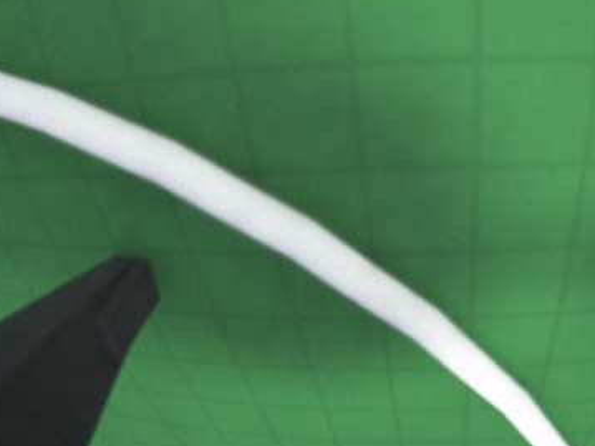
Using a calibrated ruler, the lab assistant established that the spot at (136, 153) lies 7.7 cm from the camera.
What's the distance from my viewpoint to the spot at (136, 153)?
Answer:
7.7 cm
